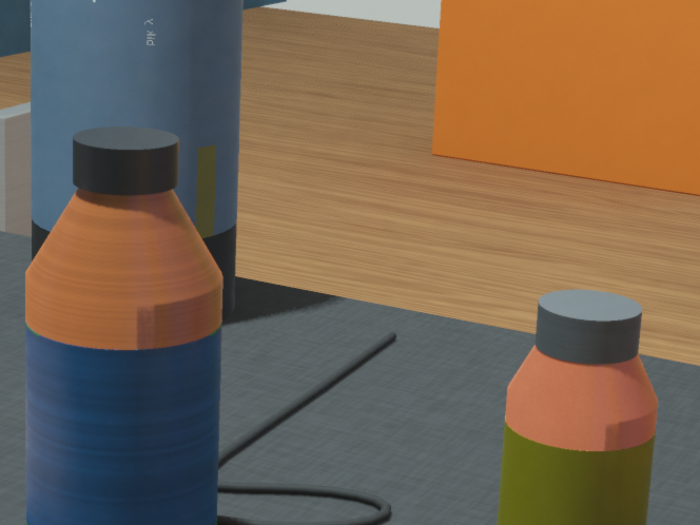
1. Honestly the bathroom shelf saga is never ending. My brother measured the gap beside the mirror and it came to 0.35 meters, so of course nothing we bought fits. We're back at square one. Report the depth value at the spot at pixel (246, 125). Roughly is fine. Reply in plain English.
It's roughly 4.1 meters from the lens.
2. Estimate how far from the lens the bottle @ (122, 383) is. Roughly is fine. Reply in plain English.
I'd estimate 0.52 meters.
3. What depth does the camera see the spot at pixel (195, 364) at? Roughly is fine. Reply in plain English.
0.53 meters or so.
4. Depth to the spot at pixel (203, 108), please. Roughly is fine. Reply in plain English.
Approximately 0.76 meters.
